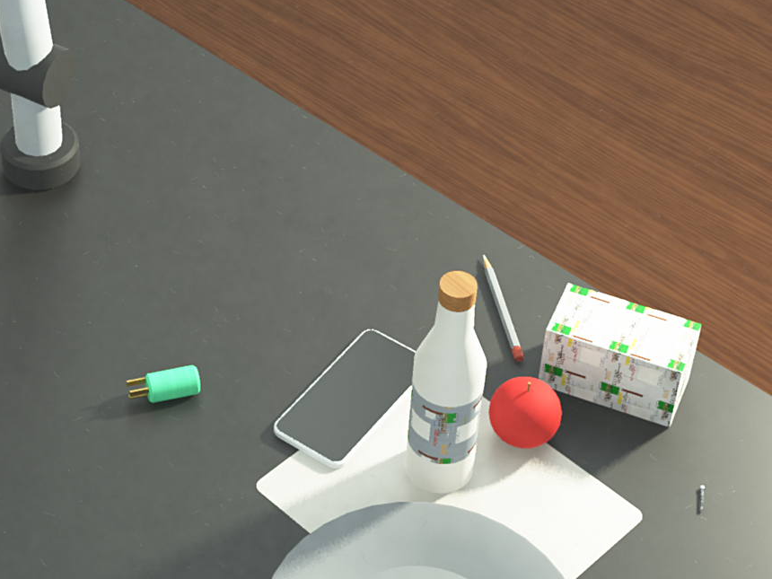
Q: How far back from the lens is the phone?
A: 5.9 feet
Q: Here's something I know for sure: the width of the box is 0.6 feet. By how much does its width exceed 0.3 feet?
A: 0.3 feet
